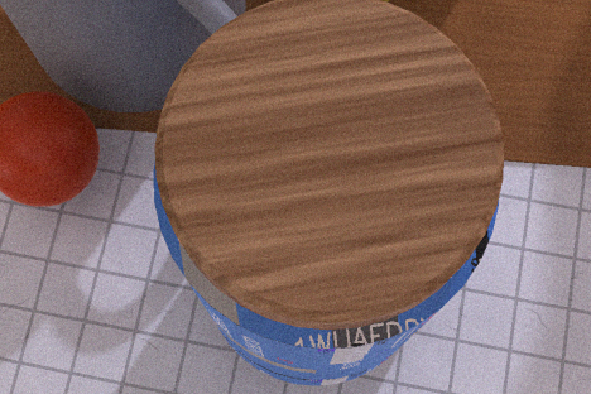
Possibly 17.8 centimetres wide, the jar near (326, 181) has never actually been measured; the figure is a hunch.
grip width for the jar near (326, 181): 8 centimetres
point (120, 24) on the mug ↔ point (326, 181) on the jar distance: 12.5 centimetres
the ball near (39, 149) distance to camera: 29.4 centimetres
